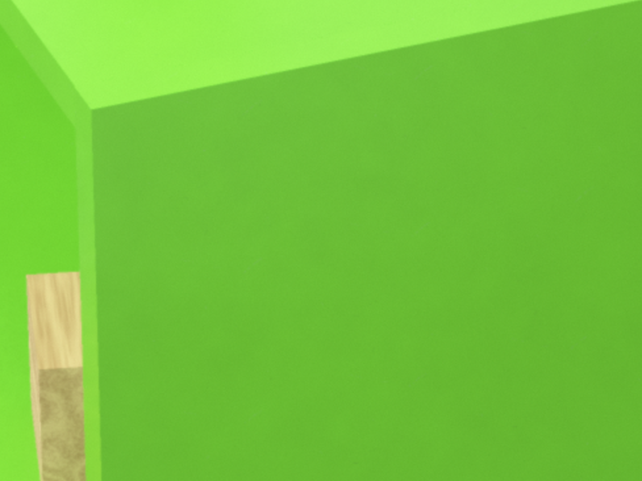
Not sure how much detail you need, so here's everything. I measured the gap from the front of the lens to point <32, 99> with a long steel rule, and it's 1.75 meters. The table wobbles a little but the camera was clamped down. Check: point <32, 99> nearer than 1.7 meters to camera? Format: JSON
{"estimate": false}

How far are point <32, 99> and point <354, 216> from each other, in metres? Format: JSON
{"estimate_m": 0.4}

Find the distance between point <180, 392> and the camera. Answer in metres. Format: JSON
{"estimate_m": 1.38}

